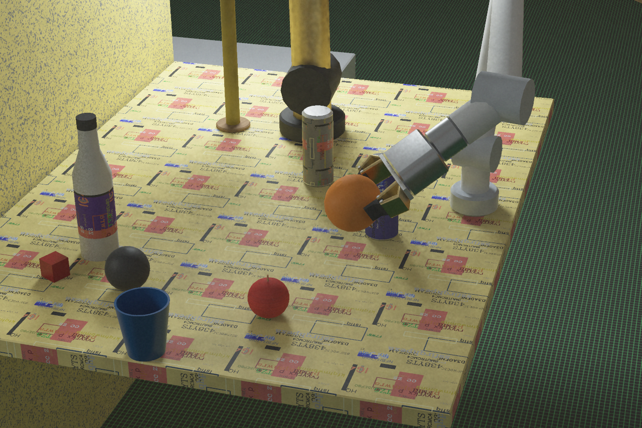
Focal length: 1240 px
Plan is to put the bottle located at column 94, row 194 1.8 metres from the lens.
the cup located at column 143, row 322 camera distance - 1.63 metres
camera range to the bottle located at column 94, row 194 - 1.86 metres
